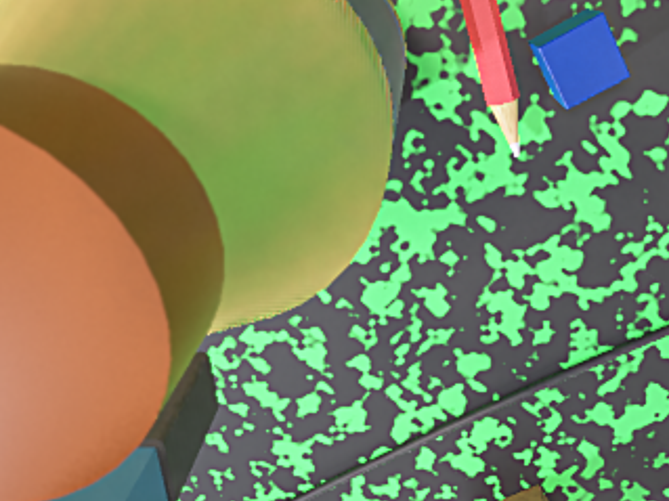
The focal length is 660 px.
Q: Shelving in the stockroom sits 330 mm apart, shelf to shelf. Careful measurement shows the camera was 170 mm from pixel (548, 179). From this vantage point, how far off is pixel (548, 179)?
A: 170 mm.
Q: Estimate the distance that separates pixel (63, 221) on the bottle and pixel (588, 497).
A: Approximately 215 mm.
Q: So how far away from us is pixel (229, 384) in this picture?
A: Approximately 208 mm.
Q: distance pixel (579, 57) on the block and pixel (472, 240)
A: Approximately 58 mm.
